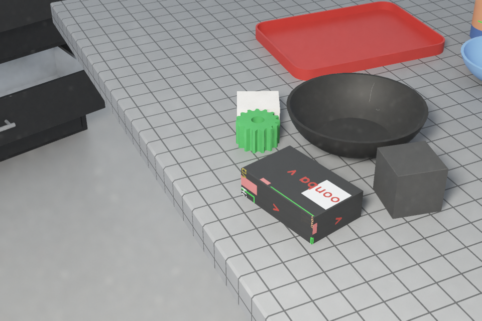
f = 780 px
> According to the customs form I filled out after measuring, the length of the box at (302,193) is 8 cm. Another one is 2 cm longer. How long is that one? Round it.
10 cm
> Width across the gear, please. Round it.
about 3 cm
